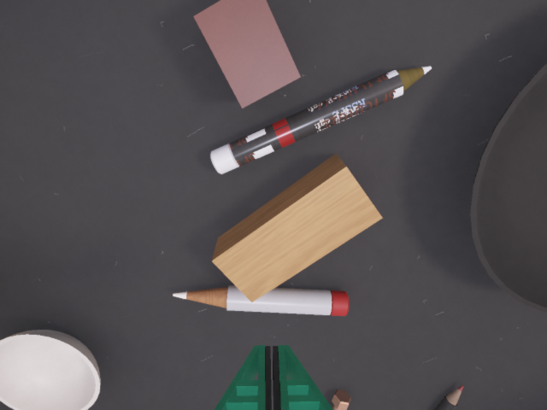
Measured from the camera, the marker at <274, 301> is 23.1 centimeters away.
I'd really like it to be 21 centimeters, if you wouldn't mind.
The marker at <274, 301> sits 23.1 centimeters from the camera.
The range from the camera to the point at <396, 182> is 21.8 centimeters.
